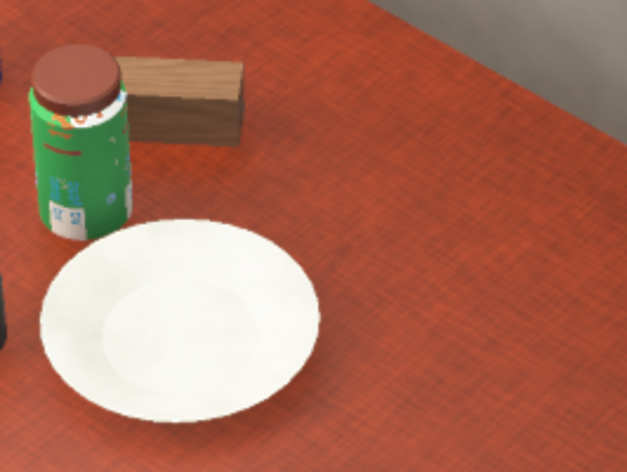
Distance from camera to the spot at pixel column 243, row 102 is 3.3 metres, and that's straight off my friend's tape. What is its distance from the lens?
3.3 metres
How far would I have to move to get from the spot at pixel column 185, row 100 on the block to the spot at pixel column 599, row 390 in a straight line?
approx. 0.5 metres
